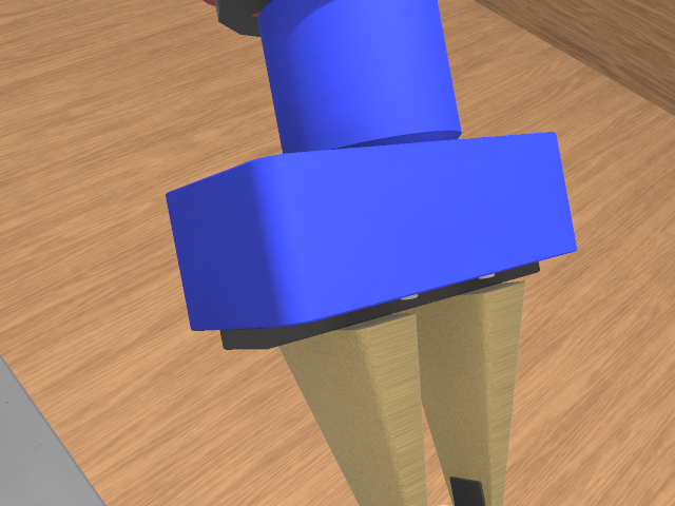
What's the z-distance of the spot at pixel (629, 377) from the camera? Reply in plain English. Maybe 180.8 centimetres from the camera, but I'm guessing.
Along the camera's viewing axis, the spot at pixel (629, 377) is 152 centimetres out.
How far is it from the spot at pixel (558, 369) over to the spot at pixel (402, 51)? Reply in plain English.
As the crow flies, the spot at pixel (558, 369) to the spot at pixel (402, 51) is 138.8 centimetres.
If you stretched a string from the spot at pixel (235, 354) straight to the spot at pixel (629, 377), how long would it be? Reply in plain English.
Straight-line distance, the spot at pixel (235, 354) to the spot at pixel (629, 377): 80.6 centimetres.
